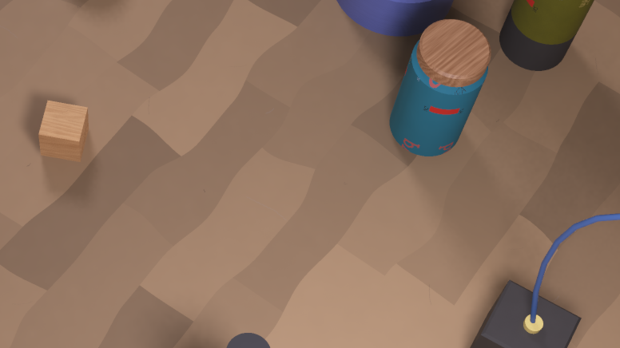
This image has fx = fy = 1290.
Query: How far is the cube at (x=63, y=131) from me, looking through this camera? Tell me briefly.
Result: About 101.1cm.
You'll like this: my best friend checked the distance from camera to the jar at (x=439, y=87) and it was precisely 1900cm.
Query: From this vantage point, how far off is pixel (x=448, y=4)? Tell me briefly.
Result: Somewhere near 113.4cm.
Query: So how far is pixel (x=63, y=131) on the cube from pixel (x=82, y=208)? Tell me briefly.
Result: roughly 6.3cm
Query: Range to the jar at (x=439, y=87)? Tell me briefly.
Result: About 99.2cm, going by the photo. Is 1900cm a typo?
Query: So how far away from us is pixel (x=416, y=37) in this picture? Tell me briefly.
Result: Looks like 114cm.
